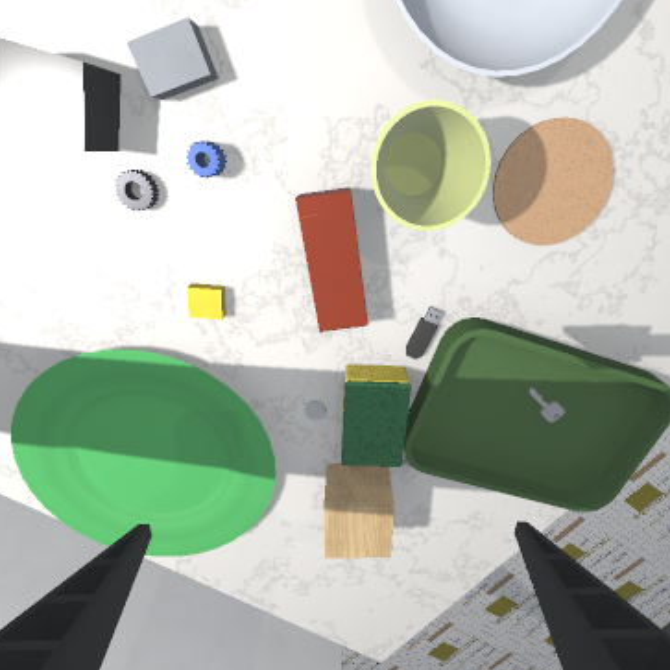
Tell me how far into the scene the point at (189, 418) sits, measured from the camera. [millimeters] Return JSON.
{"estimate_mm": 429}
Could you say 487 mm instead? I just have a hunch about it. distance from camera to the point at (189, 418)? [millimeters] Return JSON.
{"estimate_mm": 429}
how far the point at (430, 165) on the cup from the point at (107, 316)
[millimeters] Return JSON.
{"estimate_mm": 292}
